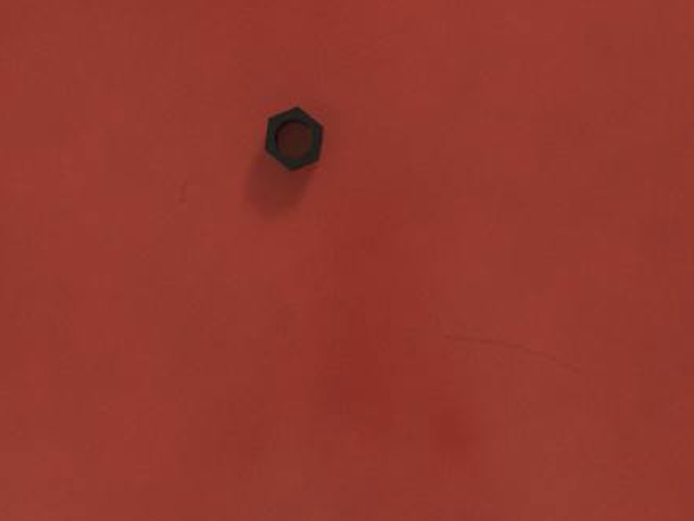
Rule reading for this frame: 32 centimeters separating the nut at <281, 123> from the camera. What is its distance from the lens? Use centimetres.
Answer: 32
